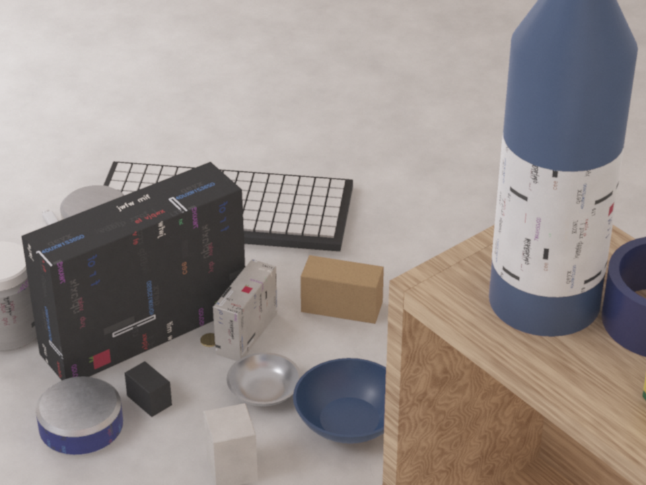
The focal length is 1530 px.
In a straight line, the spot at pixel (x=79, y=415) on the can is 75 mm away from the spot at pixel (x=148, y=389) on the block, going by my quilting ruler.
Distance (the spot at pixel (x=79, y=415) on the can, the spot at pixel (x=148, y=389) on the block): 75 mm
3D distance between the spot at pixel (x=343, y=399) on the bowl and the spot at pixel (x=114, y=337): 249 mm
